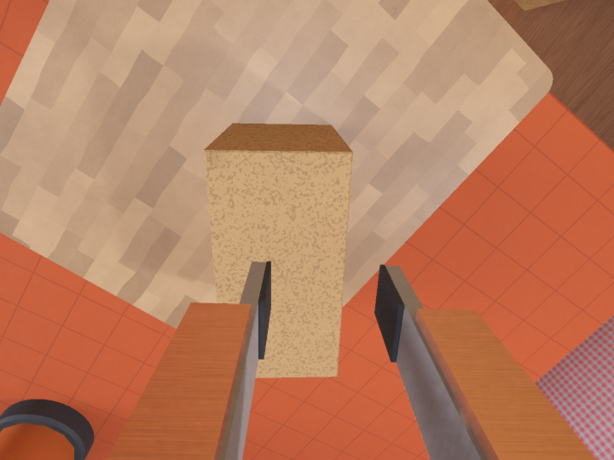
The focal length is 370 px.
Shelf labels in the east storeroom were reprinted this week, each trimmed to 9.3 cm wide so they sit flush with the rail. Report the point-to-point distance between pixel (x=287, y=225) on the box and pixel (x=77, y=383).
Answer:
Looks like 30.2 cm.
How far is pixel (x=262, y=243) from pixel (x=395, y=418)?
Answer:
About 29.7 cm.
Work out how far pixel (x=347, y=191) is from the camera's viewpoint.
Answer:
The camera is 18.6 cm from pixel (x=347, y=191).
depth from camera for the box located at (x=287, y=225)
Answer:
About 19.1 cm.
